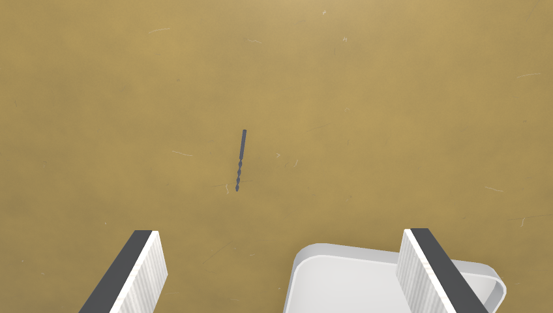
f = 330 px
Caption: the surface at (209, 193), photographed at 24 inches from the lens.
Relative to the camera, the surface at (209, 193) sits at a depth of 24 inches.
